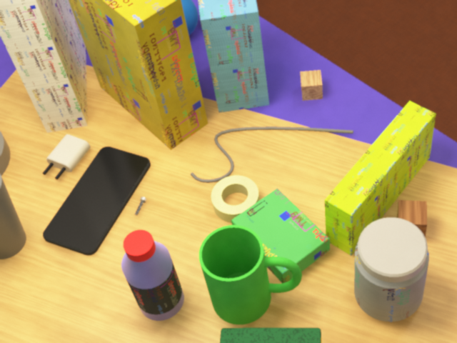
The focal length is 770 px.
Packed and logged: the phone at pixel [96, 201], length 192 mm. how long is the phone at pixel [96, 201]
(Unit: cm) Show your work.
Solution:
True size ≈ 19.2 cm (as stated)
No estimate is needed, so the answer is 19.2 cm.
